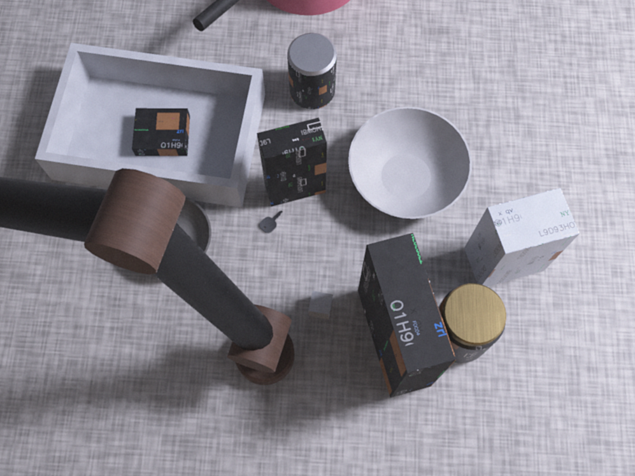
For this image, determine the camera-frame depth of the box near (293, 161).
Measured from the camera, the box near (293, 161) is 103.6 centimetres away.
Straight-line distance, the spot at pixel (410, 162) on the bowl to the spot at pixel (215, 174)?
In the real scene, the spot at pixel (410, 162) on the bowl and the spot at pixel (215, 174) are separated by 30.4 centimetres, point to point.
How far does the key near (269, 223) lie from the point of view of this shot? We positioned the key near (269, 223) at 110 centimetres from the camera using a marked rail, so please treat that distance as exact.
The depth of the key near (269, 223) is 110 centimetres.
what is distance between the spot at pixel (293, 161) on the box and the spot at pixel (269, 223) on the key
A string stretched from the spot at pixel (293, 161) on the box to the spot at pixel (269, 223) on the key would measure 14.1 centimetres.
